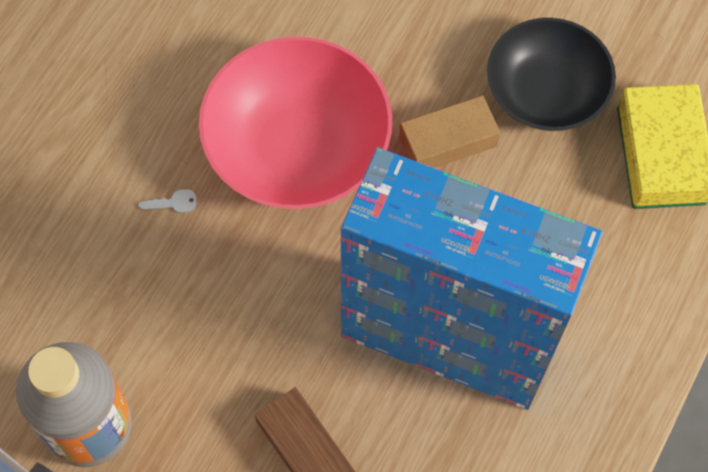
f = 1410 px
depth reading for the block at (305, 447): 998 mm
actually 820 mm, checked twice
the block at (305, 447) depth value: 820 mm
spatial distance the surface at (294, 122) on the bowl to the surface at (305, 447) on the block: 221 mm
